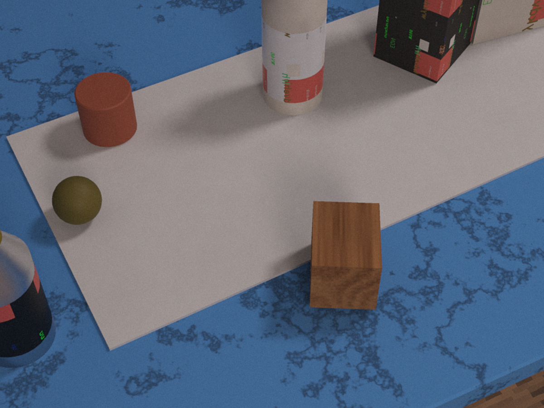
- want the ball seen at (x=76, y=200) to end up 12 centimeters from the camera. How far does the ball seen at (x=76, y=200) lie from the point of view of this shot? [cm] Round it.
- 70 centimeters.
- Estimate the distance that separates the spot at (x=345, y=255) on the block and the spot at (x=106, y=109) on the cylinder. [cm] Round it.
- 25 centimeters.
